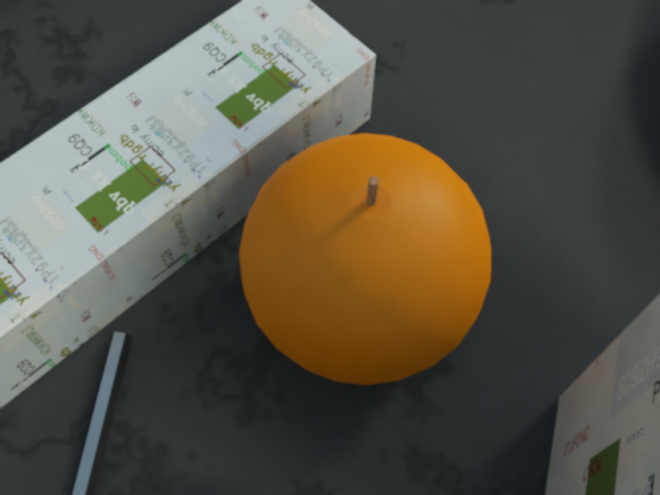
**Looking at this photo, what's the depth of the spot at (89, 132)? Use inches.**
9.5 in

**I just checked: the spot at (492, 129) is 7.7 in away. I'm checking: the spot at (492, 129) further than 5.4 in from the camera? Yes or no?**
yes

